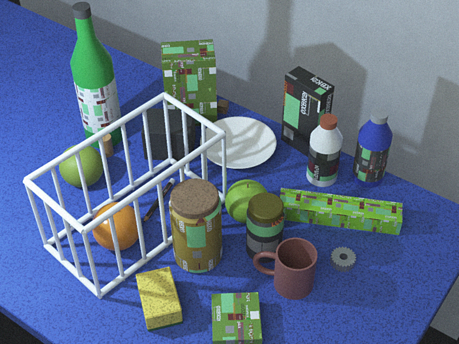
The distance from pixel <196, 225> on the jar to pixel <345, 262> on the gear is 26.8 centimetres.
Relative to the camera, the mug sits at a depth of 114 centimetres.
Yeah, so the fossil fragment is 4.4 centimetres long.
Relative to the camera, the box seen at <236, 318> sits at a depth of 105.9 centimetres.
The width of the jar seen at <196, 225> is 7.9 centimetres.
